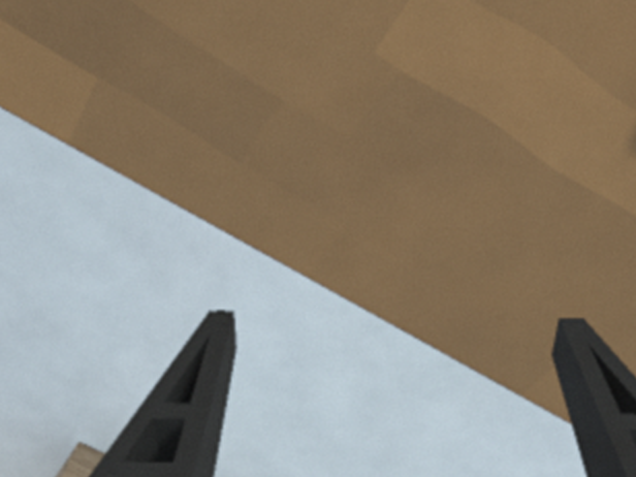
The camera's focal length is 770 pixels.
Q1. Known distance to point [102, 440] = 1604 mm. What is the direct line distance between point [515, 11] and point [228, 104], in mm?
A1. 104

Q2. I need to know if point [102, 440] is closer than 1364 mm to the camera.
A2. no

